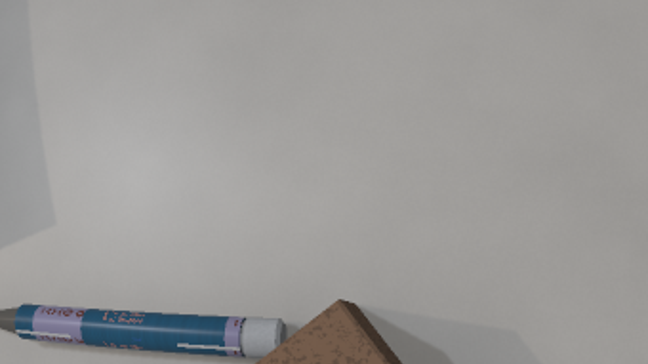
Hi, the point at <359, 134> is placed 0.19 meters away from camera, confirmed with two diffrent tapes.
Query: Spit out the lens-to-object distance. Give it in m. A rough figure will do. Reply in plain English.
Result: That's given as 0.19 meters.
